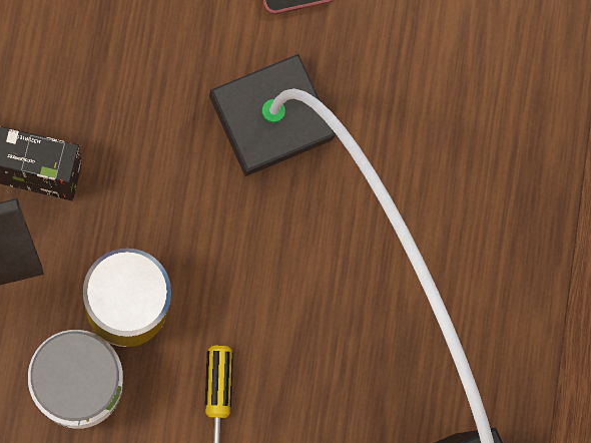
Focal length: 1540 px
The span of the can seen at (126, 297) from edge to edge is 0.07 metres.
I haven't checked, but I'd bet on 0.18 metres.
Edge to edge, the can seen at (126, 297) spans 0.07 metres.
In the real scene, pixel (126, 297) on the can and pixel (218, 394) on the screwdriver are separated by 0.14 metres, point to point.
